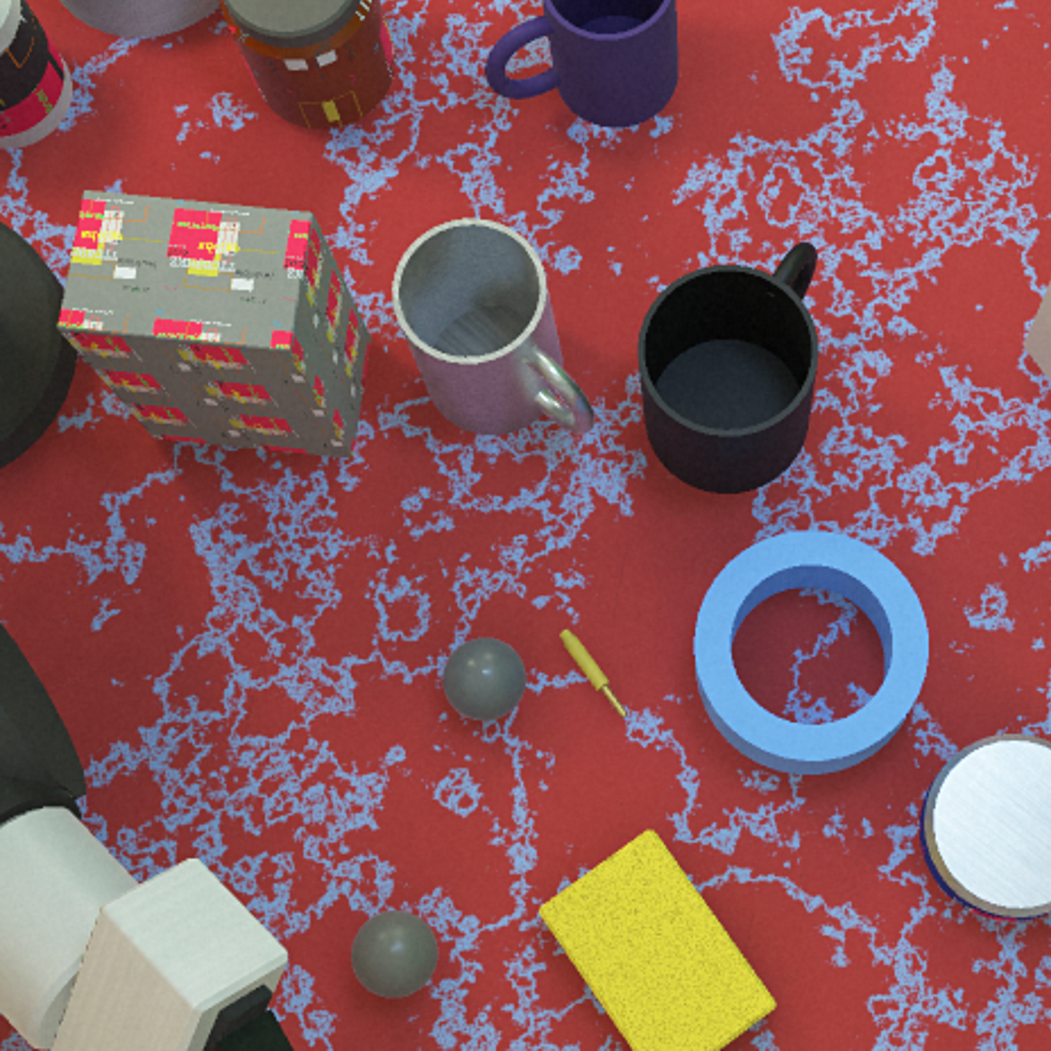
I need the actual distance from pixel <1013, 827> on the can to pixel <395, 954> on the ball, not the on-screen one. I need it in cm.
28.9 cm
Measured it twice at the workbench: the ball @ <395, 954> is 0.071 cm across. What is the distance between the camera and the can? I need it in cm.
99.3 cm
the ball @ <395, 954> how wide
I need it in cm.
It looks closer to 3.9 cm, so I'd double-check that 0.071 cm.
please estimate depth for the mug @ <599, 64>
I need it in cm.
105.1 cm
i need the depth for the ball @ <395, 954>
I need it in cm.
97.3 cm
